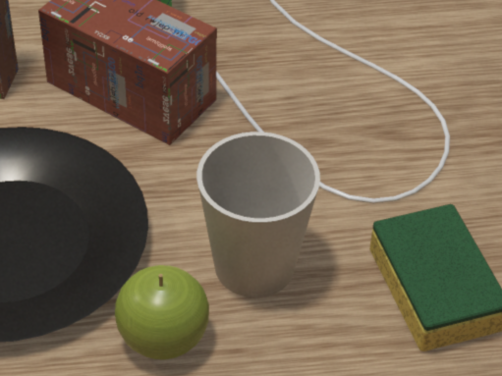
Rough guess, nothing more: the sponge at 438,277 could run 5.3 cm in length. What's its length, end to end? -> 9.8 cm
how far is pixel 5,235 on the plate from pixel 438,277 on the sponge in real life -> 30.3 cm
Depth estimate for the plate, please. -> 90 cm
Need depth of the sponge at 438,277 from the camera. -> 84.8 cm
